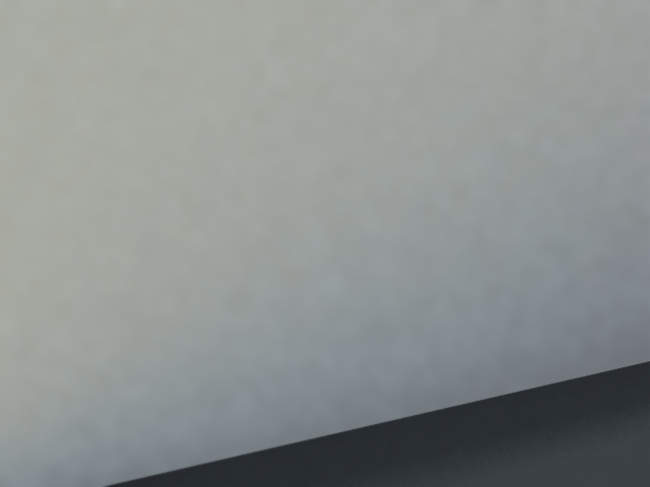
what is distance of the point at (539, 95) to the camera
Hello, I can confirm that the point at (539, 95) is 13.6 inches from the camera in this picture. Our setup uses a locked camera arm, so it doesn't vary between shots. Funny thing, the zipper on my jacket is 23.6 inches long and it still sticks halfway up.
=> 13.6 inches
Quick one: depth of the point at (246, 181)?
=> 11.2 inches
